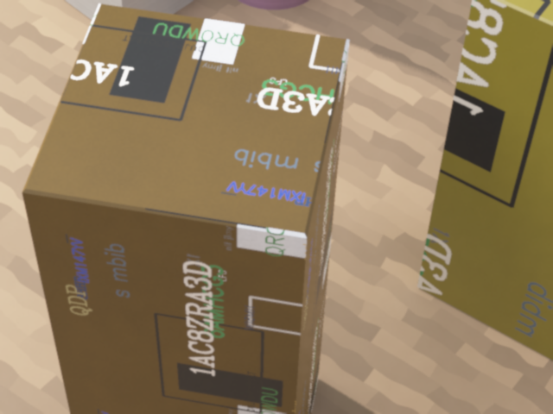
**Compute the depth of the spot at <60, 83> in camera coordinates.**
About 23.8 inches.

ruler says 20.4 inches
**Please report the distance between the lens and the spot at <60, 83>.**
20.4 inches.

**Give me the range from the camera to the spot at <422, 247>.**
About 18.4 inches.

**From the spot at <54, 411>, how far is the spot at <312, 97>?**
About 7.1 inches.

